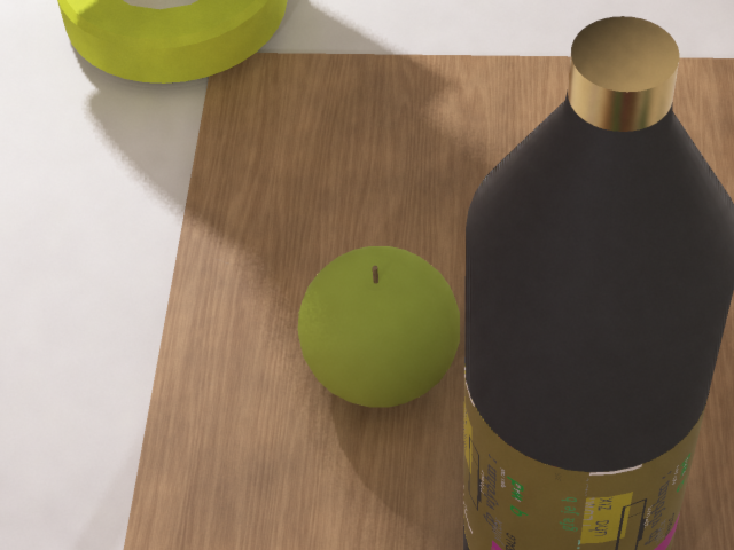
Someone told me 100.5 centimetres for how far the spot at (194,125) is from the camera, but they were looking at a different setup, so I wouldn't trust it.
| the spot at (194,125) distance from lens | 84.2 centimetres |
